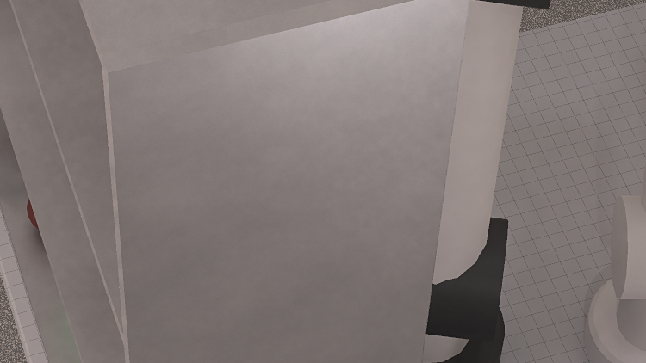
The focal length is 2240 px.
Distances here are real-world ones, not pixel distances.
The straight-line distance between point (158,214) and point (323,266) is 13 cm.
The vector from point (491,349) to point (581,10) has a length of 155 cm.
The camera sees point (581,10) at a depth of 331 cm.
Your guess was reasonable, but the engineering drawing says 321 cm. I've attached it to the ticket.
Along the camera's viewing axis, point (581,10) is 321 cm out.
